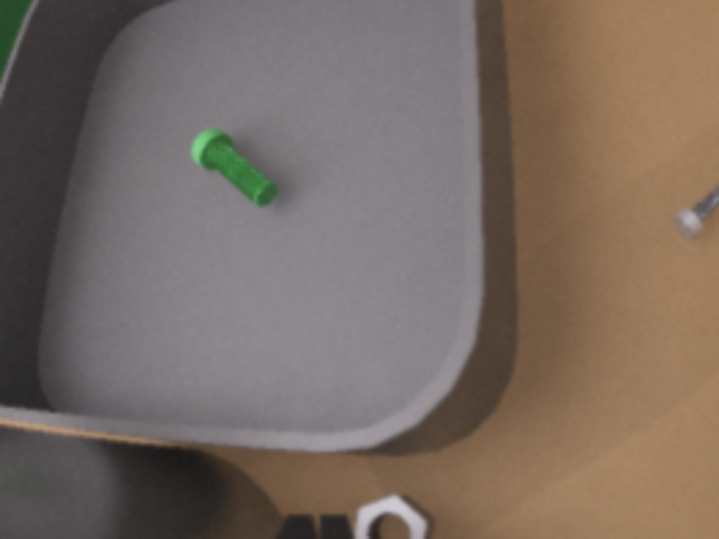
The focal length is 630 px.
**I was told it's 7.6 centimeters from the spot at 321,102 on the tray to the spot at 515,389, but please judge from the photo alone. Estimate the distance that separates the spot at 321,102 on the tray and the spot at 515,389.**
Approximately 10 centimeters.

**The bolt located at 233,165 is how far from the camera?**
Approximately 17.7 centimeters.

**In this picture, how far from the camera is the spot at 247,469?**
Approximately 16.1 centimeters.

